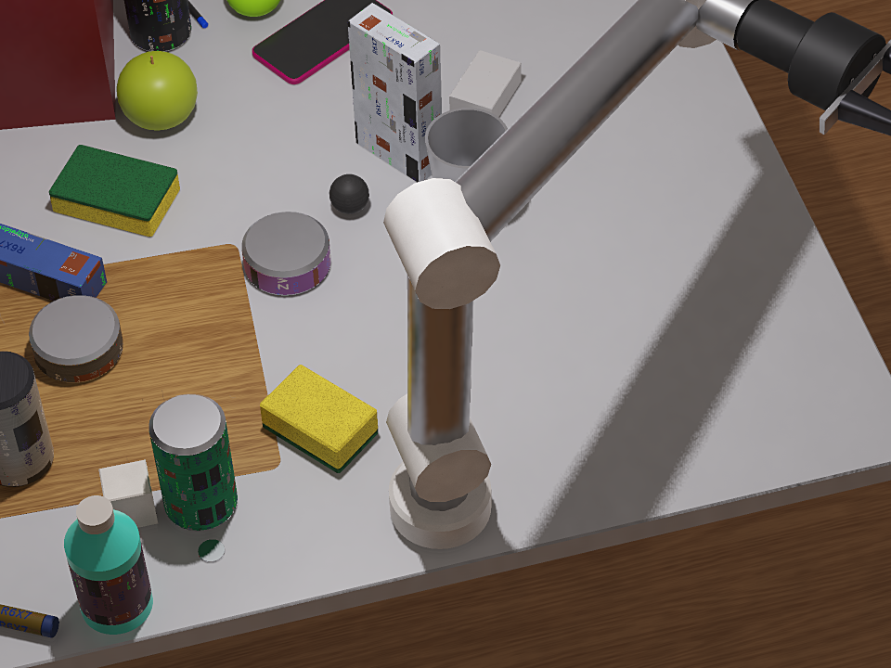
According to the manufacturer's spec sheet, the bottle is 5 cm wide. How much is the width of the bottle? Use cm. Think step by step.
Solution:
Physical size ≈ 5.0 cm, as given
No estimate is needed, so the answer is 5.0 cm.
